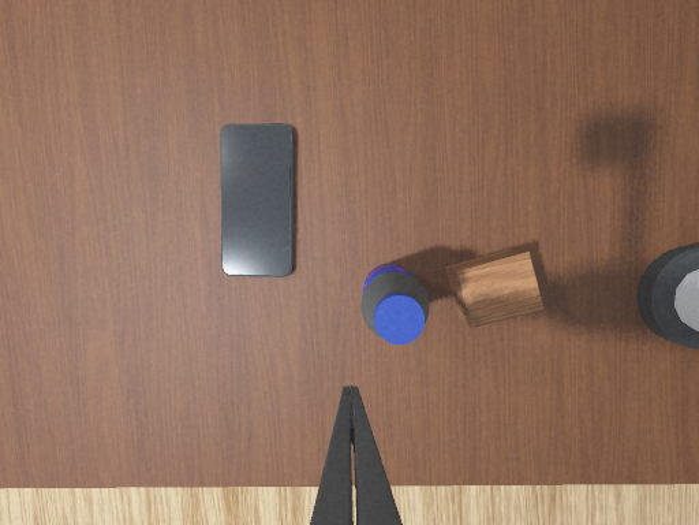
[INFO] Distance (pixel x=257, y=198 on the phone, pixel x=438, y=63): 20.5 cm
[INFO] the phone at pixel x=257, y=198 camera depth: 33.4 cm
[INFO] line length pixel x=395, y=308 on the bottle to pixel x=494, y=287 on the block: 11.8 cm
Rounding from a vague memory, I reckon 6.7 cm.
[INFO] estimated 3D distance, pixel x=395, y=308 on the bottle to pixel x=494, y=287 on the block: 11.8 cm
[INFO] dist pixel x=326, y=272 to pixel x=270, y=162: 11.5 cm
